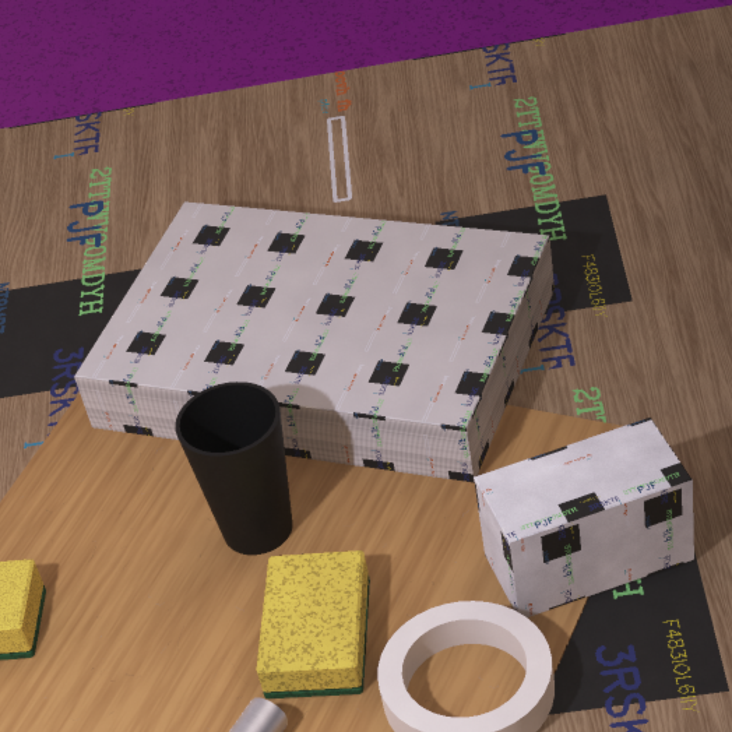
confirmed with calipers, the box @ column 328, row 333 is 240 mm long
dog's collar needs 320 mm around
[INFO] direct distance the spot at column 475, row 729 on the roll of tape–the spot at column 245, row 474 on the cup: 180 mm
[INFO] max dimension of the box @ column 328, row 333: 240 mm
